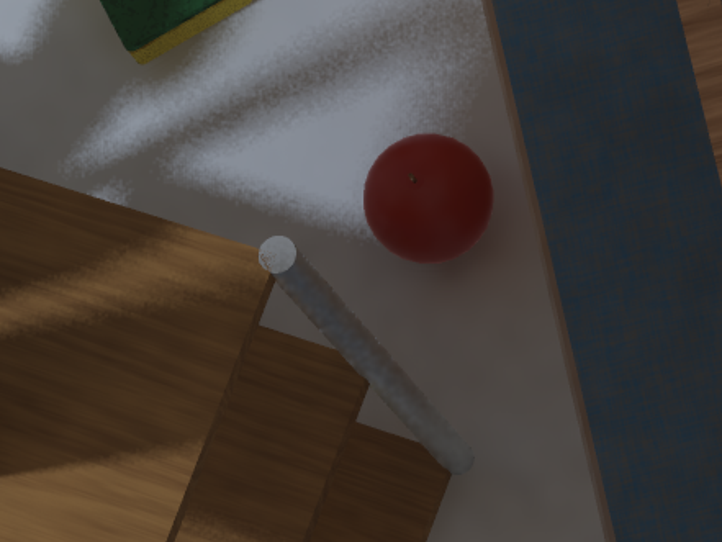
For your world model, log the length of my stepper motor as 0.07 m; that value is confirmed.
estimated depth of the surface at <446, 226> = 2.65 m.
